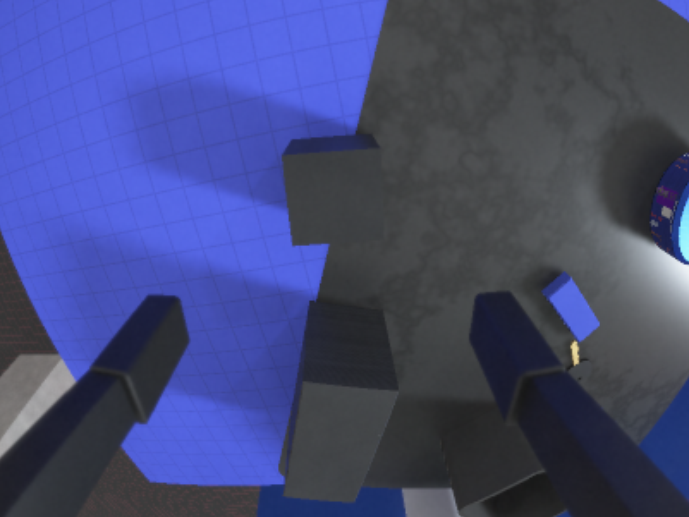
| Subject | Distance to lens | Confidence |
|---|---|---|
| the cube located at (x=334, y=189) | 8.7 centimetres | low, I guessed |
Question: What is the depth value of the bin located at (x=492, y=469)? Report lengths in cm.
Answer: about 27.7 centimetres

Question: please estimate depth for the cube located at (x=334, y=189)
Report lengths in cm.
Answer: about 18.6 centimetres

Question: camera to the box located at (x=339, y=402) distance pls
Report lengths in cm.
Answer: about 20.2 centimetres

